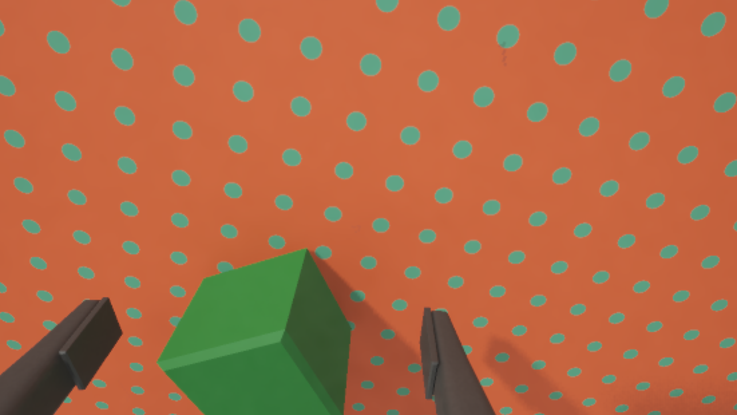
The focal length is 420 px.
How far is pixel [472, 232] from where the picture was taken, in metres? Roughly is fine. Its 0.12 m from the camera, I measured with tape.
0.12 m

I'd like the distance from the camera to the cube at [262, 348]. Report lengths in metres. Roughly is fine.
around 0.1 m

